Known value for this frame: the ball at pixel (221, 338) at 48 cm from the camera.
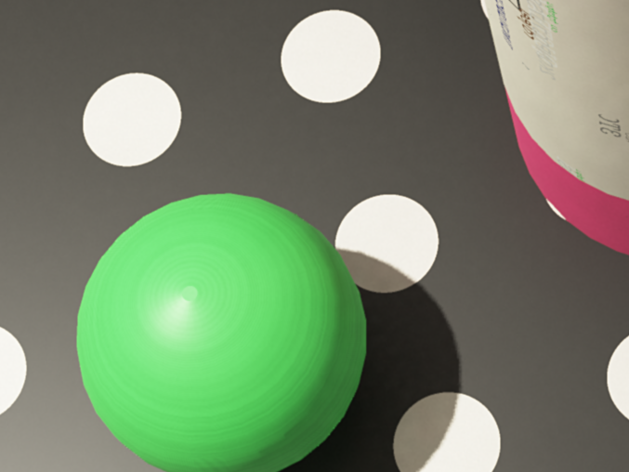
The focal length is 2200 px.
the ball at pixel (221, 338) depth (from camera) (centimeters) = 48
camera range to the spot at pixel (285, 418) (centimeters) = 48.9
